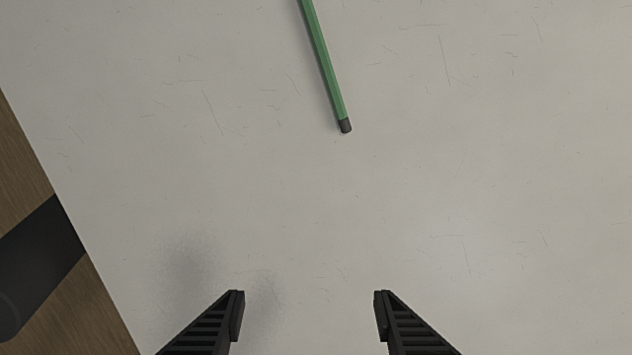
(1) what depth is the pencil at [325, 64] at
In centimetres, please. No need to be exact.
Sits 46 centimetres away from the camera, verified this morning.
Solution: 46 centimetres
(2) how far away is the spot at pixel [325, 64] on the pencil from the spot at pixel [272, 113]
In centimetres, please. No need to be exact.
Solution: 8 centimetres
